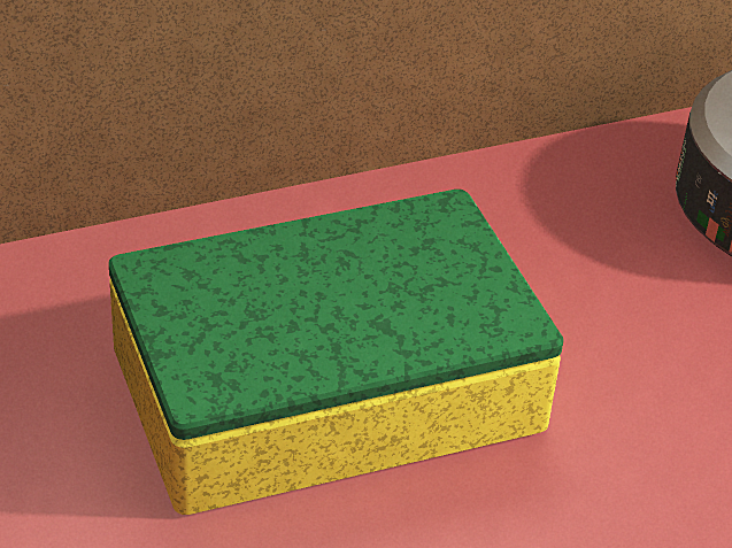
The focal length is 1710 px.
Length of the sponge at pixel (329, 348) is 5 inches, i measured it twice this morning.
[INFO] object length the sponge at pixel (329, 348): 5 inches
